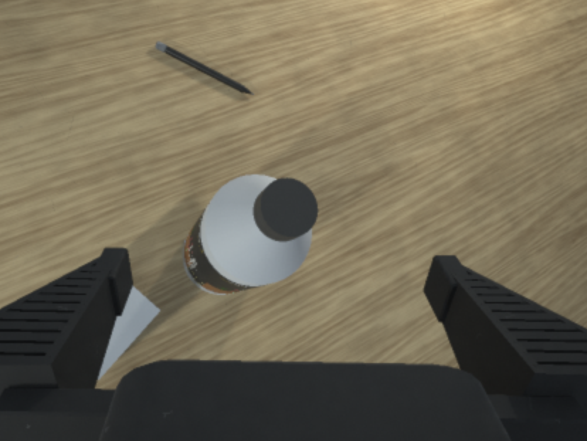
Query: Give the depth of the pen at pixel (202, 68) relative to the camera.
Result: Roughly 0.373 metres
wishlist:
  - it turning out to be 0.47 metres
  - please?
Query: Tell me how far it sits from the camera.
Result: Roughly 0.373 metres
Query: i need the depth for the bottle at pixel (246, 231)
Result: Roughly 0.216 metres
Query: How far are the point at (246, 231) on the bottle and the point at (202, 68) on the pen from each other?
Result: Roughly 0.224 metres
